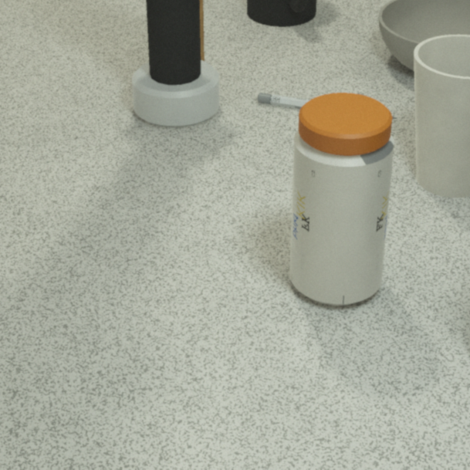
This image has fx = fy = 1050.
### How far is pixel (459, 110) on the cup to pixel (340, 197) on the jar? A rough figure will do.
Approximately 16 centimeters.

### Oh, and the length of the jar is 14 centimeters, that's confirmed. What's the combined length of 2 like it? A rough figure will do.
28 centimeters.

